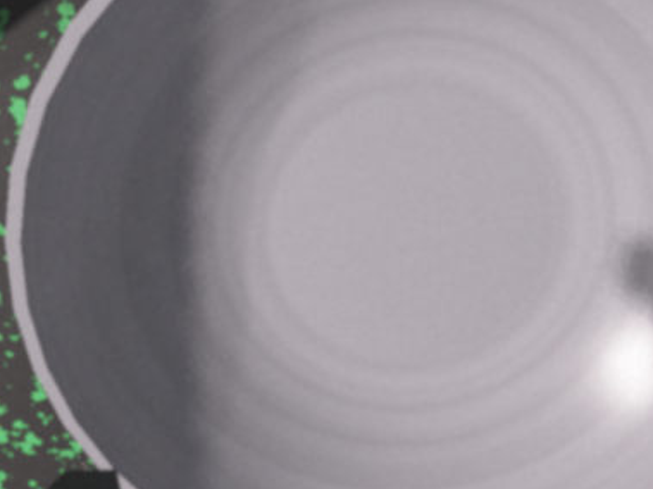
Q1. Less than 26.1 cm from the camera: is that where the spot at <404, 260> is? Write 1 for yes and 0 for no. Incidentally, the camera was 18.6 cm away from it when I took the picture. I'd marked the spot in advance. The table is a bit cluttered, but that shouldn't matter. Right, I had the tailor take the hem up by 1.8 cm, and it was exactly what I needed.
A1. 1

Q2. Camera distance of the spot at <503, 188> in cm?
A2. 17.9 cm

